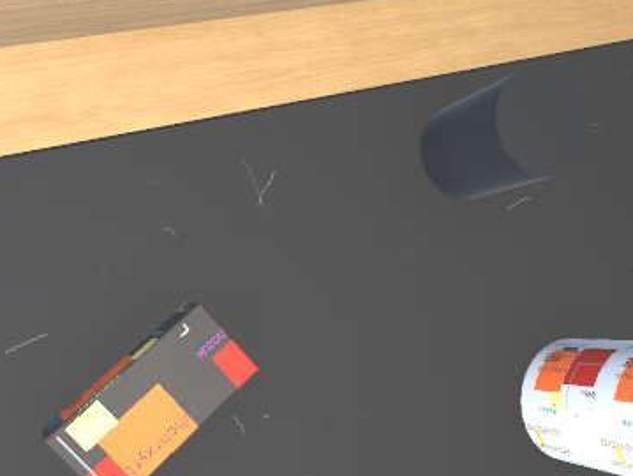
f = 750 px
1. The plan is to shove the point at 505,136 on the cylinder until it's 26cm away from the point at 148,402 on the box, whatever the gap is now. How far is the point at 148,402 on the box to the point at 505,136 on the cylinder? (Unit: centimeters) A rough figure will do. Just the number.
21
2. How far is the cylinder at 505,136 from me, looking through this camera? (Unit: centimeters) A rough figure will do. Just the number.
36
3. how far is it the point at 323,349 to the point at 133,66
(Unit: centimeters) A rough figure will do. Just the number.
86
